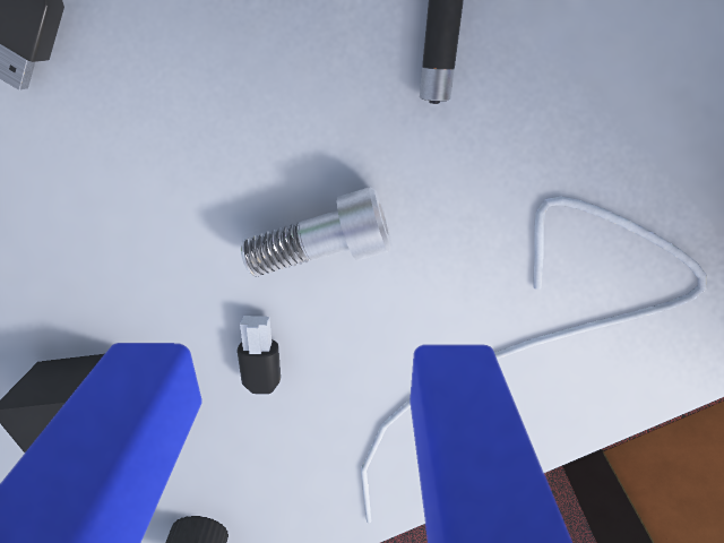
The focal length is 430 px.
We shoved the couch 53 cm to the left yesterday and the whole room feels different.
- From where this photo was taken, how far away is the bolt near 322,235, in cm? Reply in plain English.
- 15 cm.
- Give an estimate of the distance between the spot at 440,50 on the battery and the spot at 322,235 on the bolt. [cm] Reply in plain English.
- Close to 7 cm.
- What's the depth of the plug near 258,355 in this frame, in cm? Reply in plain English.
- Estimated at 19 cm.
